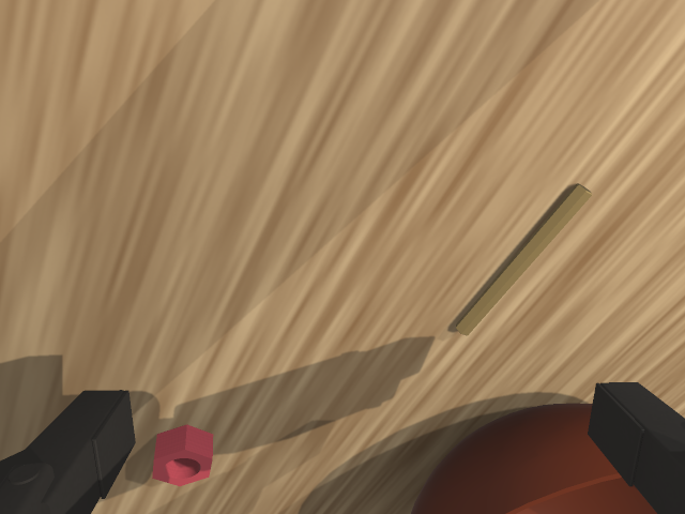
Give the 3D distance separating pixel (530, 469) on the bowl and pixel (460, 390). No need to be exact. approximately 4 centimetres
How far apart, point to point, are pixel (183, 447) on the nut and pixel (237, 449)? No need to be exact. approximately 3 centimetres
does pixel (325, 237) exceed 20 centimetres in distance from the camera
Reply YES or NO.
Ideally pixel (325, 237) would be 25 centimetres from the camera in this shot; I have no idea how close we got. NO
